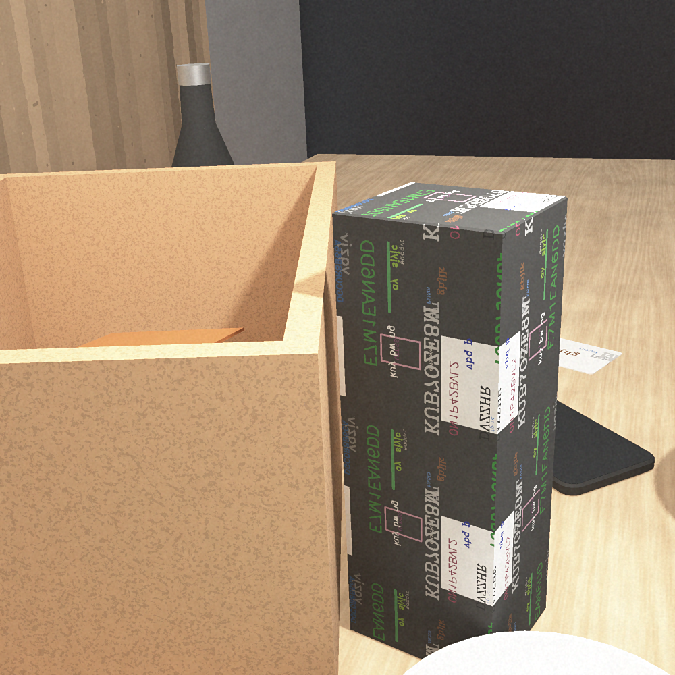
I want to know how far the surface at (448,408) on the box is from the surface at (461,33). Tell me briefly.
Around 297.7 cm.

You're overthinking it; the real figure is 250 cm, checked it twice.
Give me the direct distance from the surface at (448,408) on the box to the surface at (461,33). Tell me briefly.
250 cm

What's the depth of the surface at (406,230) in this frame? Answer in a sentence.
It's 28.8 cm away.

